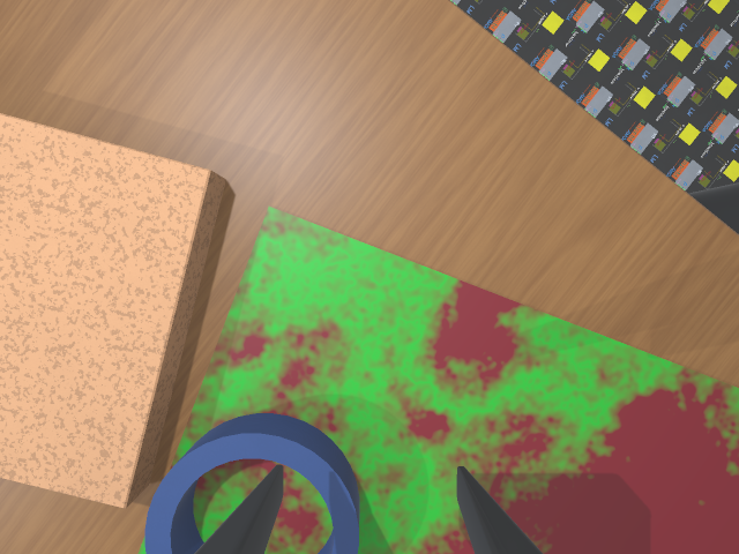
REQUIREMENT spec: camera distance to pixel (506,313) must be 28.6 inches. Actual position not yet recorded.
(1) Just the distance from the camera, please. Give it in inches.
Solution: 8
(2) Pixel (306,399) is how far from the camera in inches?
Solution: 8
